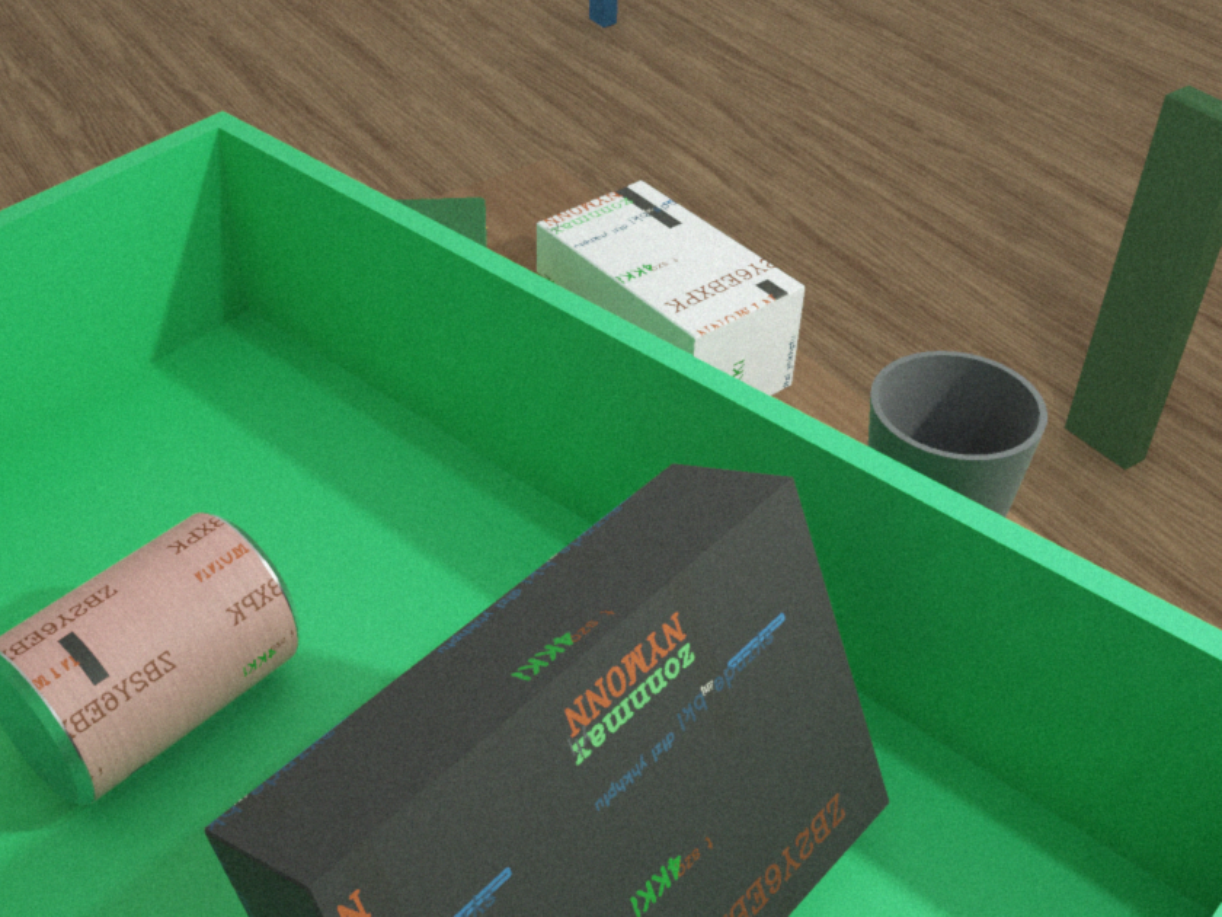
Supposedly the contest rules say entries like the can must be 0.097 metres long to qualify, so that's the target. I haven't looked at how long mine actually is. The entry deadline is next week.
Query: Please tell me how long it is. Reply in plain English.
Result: 0.124 metres, roughly.
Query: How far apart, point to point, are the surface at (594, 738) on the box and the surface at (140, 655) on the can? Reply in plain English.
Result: Estimated: 0.202 metres.
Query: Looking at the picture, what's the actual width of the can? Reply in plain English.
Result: It's about 0.071 metres across.
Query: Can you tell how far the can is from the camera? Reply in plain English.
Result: 0.554 metres from the camera.
